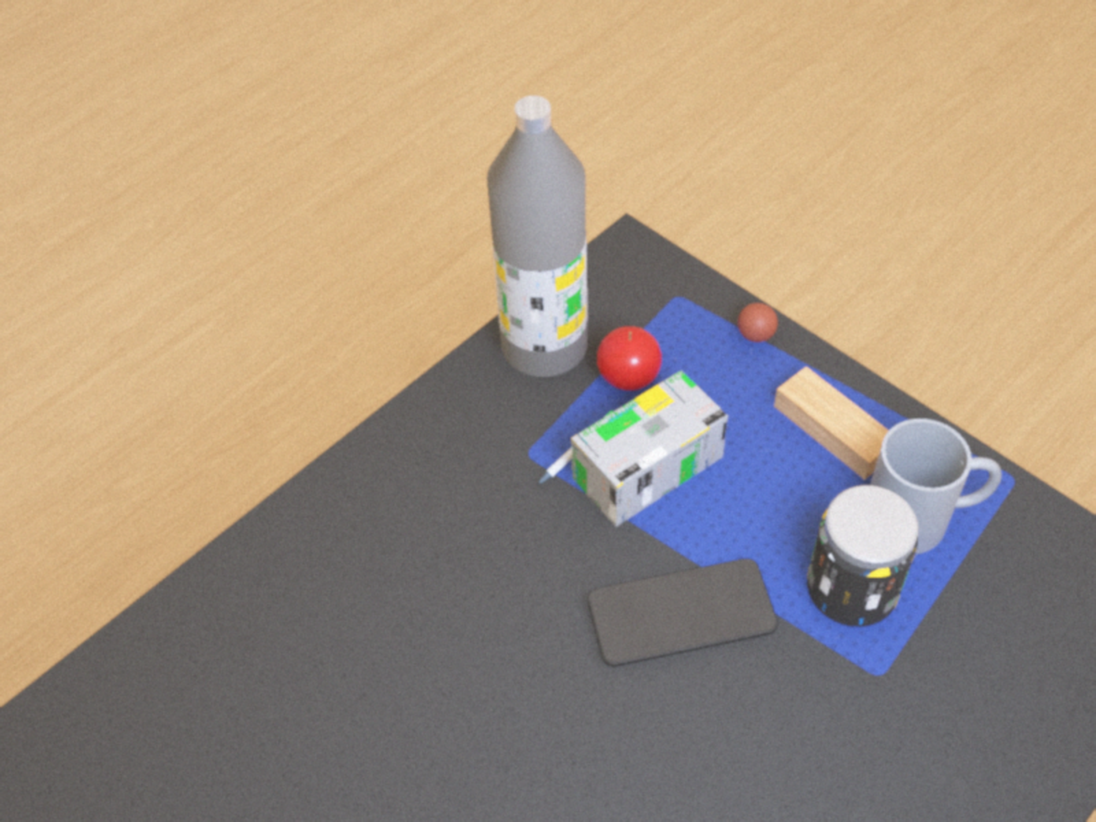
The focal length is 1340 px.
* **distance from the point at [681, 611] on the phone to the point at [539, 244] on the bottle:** 13.7 in.
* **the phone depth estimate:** 46.5 in.
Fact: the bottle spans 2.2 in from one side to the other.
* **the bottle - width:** 2.2 in.
